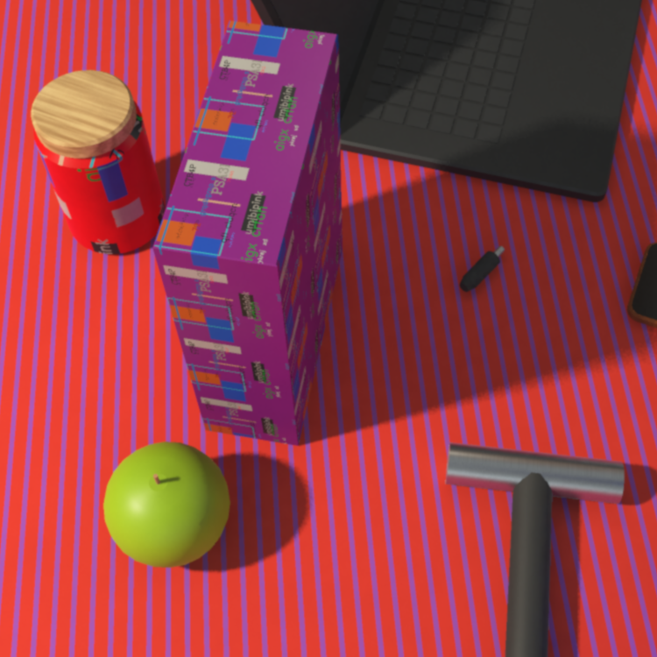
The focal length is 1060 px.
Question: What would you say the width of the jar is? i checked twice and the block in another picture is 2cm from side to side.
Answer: Roughly 7cm.

